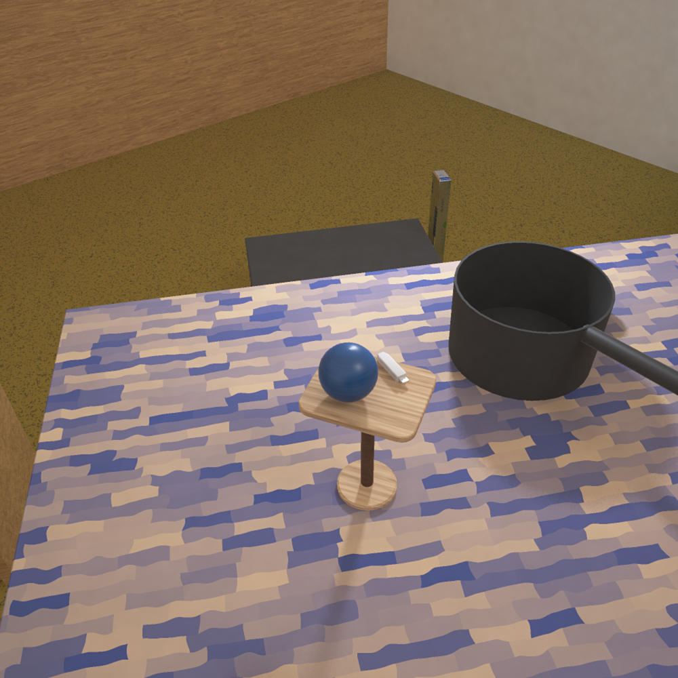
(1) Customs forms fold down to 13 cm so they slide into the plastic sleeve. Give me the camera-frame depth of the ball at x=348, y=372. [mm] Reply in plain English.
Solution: The range from the camera to the ball at x=348, y=372 is 588 mm.
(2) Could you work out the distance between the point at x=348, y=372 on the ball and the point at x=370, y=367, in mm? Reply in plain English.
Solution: In the real scene, the point at x=348, y=372 on the ball and the point at x=370, y=367 are separated by 23 mm, point to point.
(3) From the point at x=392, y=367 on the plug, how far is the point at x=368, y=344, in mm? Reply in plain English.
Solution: The distance from the point at x=392, y=367 on the plug to the point at x=368, y=344 is 276 mm.
